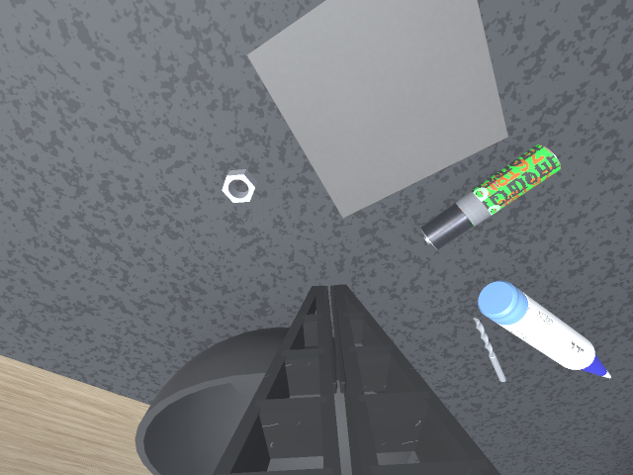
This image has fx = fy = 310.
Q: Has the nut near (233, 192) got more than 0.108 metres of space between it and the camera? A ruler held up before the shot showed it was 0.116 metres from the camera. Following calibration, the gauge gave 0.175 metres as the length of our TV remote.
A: yes
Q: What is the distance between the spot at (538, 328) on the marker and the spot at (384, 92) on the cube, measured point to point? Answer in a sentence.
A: The distance from the spot at (538, 328) on the marker to the spot at (384, 92) on the cube is 0.13 metres.
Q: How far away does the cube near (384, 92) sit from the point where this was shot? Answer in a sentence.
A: The cube near (384, 92) has a depth from the camera of 0.064 metres.
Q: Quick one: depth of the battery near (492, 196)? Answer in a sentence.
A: Seen from the camera, the battery near (492, 196) lies at a depth of 0.11 metres.
